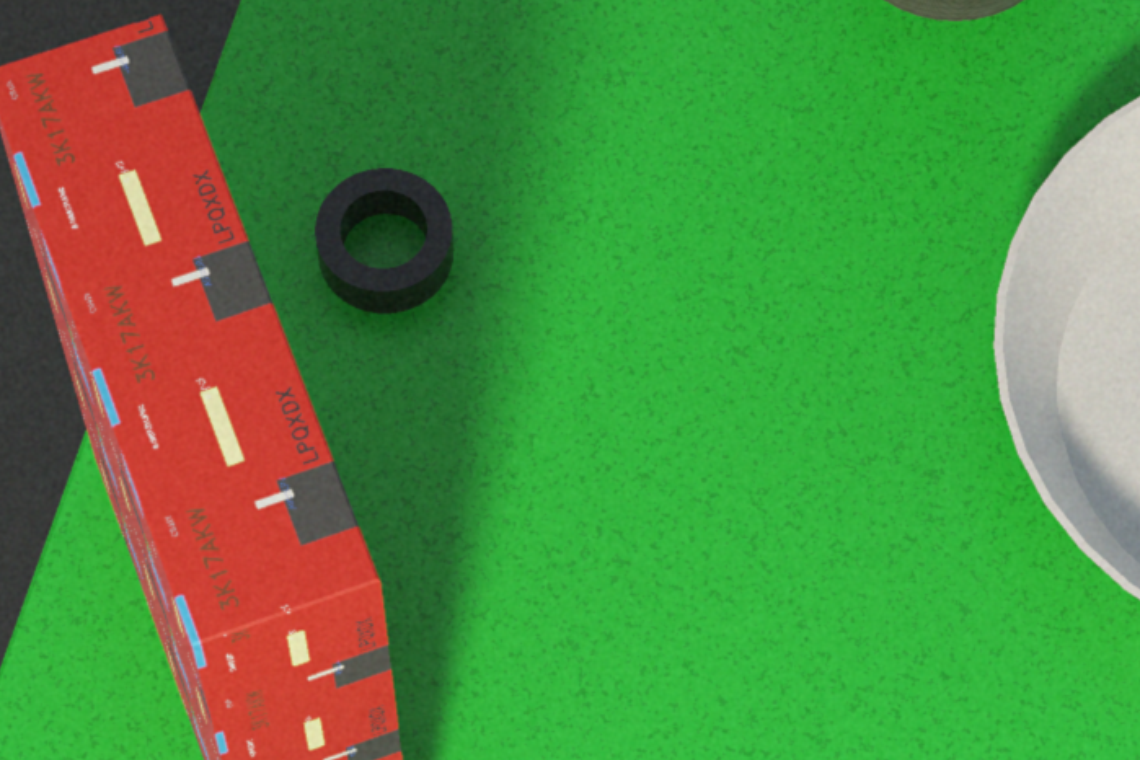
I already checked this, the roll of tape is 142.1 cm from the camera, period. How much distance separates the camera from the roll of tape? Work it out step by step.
Depth = 142.1 cm, as given
Answer: 142.1 cm
